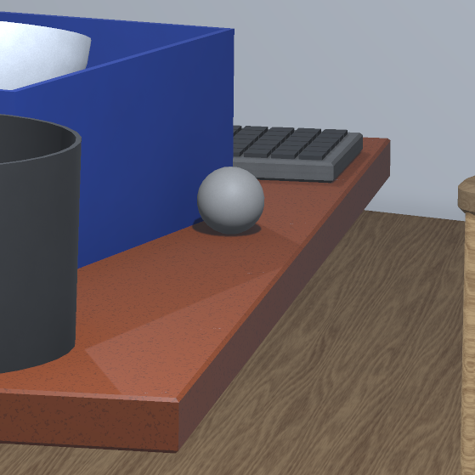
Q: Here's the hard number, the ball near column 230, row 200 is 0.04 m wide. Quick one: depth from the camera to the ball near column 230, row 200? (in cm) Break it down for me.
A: Physical span: about 4.0 cm (as stated)
Opposite edges: (197, 200), (263, 200)
Apparent span = 263 - 197 = 66 px
Focal length: about 3990 px
Depth = focal length * physical span / apparent span = 3990 * 4.0 / 66 = 241.8 cm
